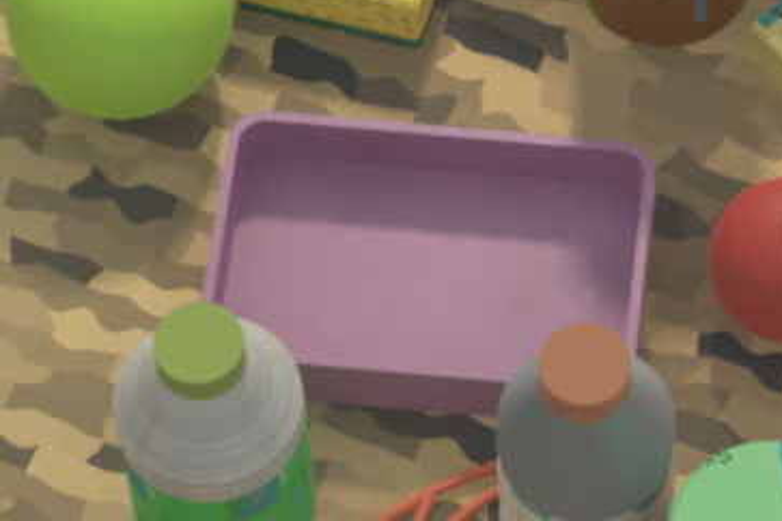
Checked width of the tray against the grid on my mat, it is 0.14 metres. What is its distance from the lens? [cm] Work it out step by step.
True span = 14.0 cm, as given
Edges: (415, 410), (439, 125)
Apparent span = √((439 - 415)² + (410 - 125)²) = 286 px
Focal length ≈ 4820 px
Distance from the camera = focal length · true span / apparent span = 4820 · 14.0 / 286 = 235.9 cm
